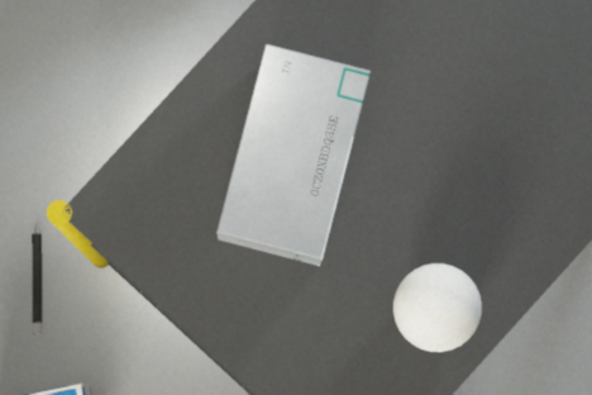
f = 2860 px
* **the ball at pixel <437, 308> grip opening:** 0.06 m.
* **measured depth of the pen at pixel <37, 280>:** 2.4 m.
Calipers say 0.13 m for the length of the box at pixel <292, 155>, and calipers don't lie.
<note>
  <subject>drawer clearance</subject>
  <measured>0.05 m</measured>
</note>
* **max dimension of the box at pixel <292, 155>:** 0.13 m.
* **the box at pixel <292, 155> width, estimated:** 0.07 m.
